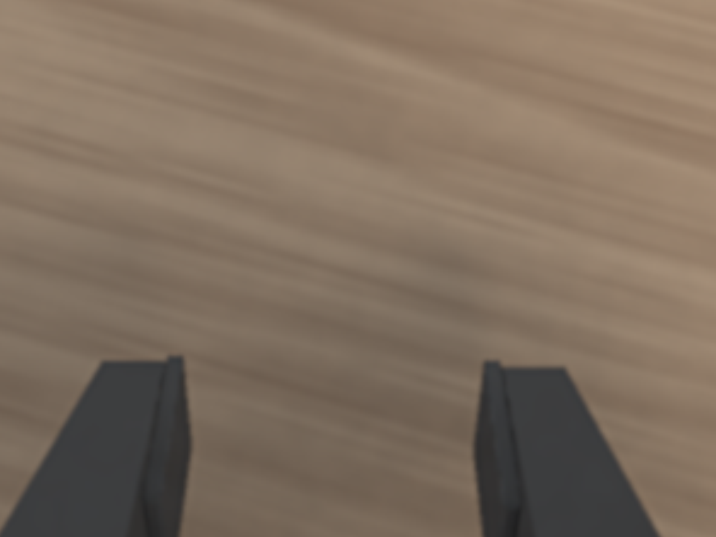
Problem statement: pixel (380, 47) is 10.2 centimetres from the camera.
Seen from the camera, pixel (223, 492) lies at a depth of 9.8 centimetres.
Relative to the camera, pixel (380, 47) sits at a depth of 10.2 centimetres.
